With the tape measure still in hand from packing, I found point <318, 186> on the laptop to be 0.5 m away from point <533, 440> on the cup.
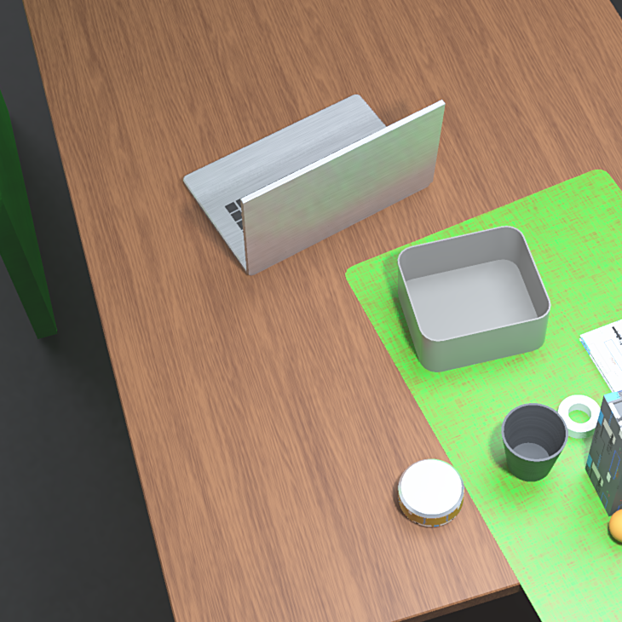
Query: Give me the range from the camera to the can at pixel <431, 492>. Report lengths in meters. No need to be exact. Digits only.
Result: 1.8
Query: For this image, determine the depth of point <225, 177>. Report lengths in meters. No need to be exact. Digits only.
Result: 2.2
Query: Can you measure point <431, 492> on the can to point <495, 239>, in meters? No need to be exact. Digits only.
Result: 0.4
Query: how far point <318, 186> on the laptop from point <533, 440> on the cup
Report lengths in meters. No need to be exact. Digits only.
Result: 0.5
